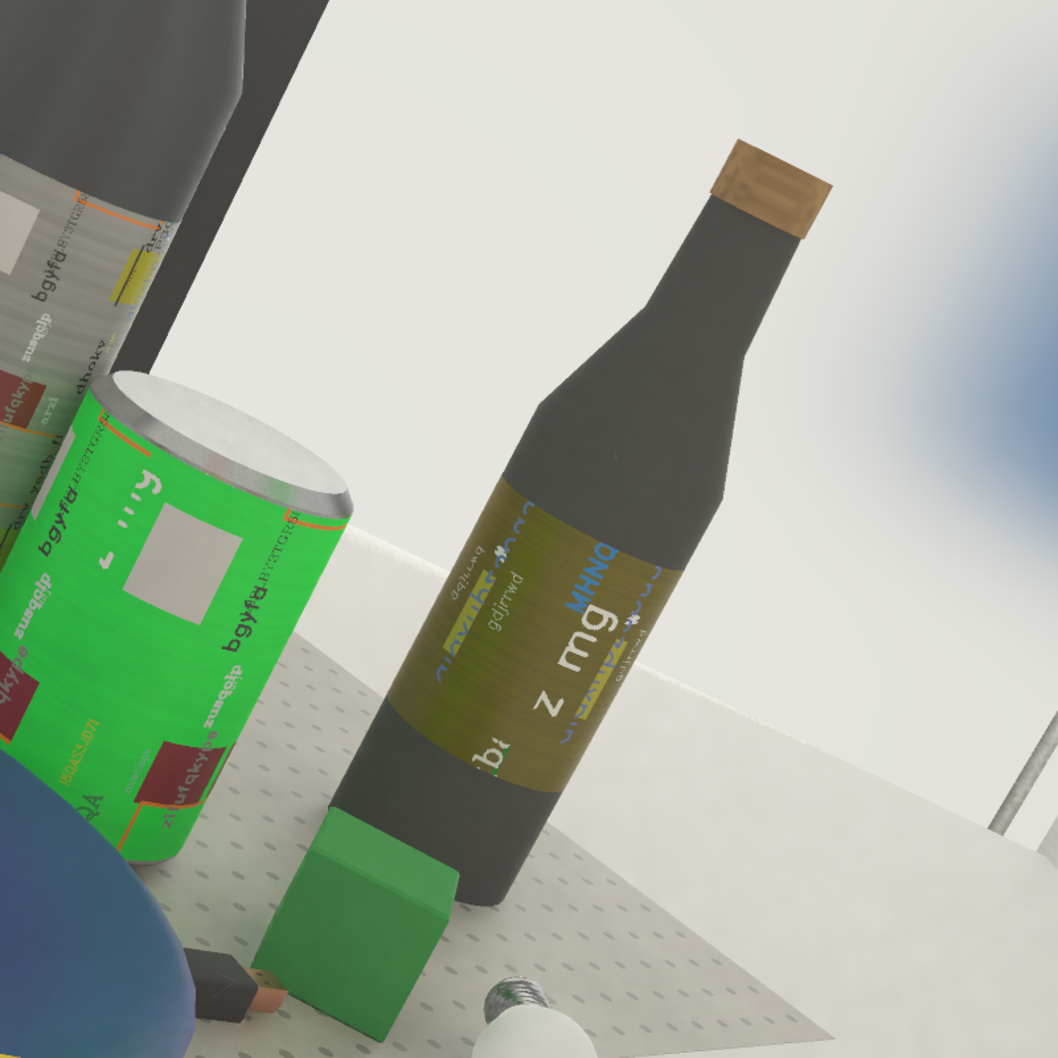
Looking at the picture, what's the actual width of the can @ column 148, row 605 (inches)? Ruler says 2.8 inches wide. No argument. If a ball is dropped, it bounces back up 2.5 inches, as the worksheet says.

2.8 inches

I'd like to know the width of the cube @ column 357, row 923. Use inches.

1.5 inches

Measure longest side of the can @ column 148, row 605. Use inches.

4.2 inches

